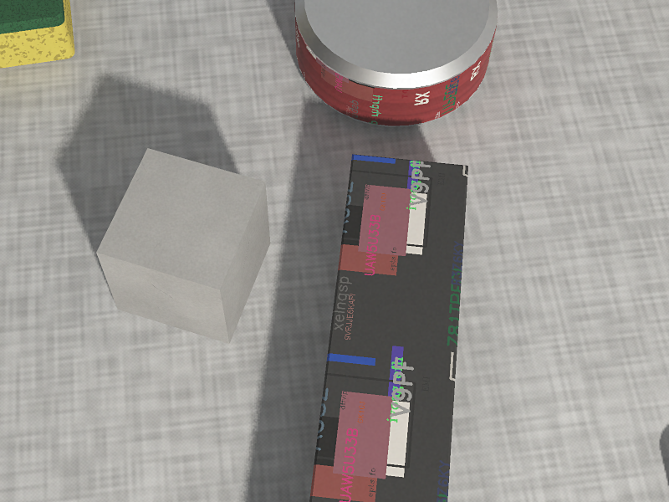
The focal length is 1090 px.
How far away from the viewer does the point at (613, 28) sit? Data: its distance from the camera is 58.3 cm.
58.3 cm
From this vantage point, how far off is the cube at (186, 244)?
45.5 cm
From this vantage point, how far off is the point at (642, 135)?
55 cm
